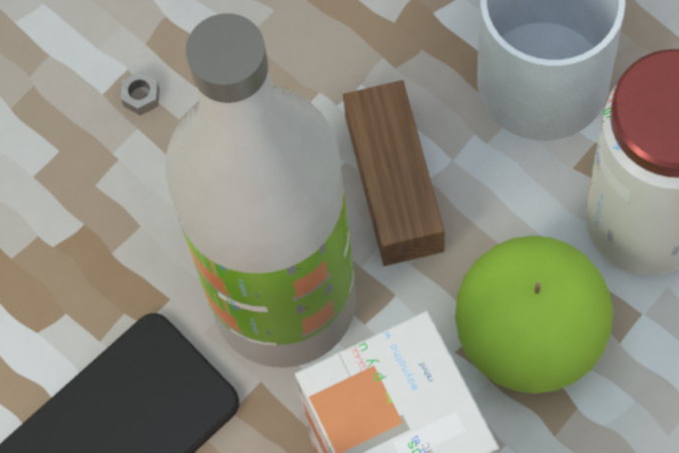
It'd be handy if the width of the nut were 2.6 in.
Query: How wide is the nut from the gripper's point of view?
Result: About 0.9 in.
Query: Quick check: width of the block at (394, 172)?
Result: About 1.3 in.
